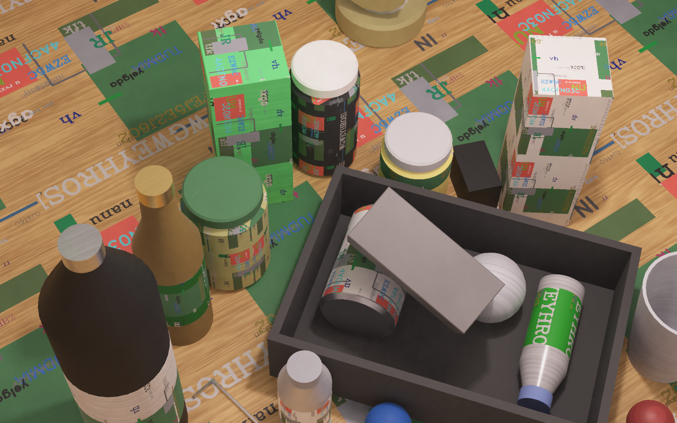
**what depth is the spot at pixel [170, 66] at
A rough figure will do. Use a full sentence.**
The depth of the spot at pixel [170, 66] is 1.24 metres.

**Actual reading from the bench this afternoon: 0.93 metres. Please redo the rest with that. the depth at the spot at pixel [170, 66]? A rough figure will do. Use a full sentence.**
The spot at pixel [170, 66] has a depth from the camera of 0.93 metres.

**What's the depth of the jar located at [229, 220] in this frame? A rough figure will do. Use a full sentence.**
The distance from the camera to the jar located at [229, 220] is 0.74 metres.

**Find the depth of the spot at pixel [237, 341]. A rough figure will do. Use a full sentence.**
In camera coordinates, the spot at pixel [237, 341] has a depth of 0.79 metres.

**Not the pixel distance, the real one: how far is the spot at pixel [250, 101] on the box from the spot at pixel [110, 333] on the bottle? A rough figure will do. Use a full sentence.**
The distance from the spot at pixel [250, 101] on the box to the spot at pixel [110, 333] on the bottle is 0.22 metres.

